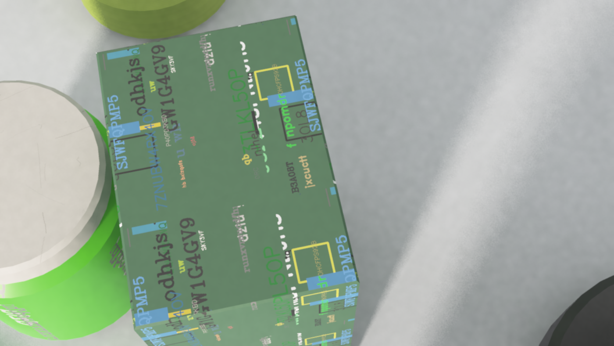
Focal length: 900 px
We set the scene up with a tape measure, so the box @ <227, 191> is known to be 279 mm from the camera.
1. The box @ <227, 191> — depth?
279 mm
